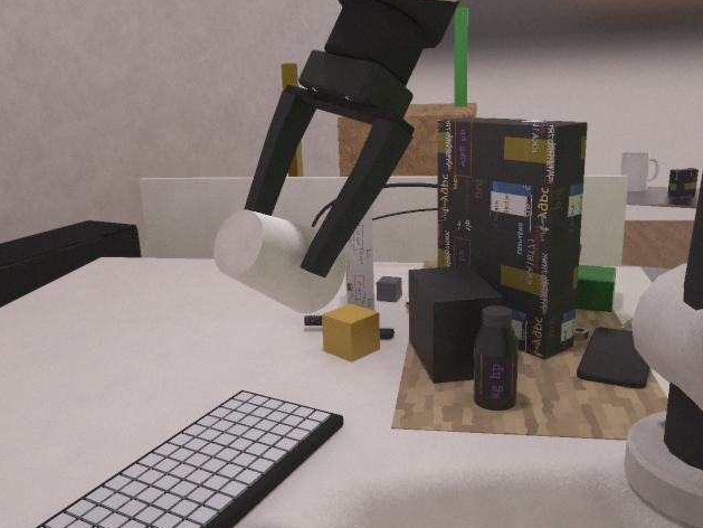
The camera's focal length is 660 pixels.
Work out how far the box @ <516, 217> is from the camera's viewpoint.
0.791 m
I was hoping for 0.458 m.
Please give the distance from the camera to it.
0.791 m
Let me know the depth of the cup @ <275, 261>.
0.434 m
